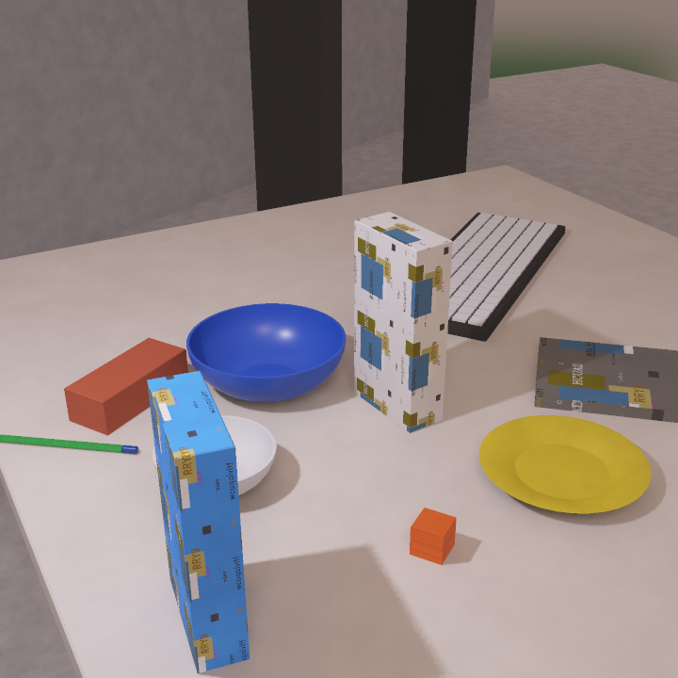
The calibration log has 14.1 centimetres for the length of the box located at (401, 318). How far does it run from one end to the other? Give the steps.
Real span ~ 14.1 cm, as given
There's nothing to calculate: the length is 14.1 cm.
